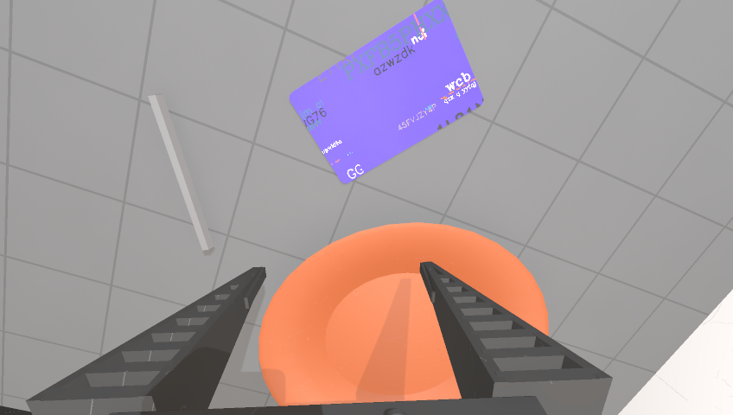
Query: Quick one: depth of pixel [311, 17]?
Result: Roughly 139 millimeters
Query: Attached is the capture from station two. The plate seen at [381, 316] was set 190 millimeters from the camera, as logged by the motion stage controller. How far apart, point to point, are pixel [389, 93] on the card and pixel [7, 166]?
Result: Roughly 198 millimeters
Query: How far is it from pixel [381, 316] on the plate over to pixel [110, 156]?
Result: Roughly 174 millimeters
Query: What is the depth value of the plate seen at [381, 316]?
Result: 190 millimeters
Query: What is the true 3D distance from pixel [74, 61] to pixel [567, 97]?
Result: Roughly 239 millimeters
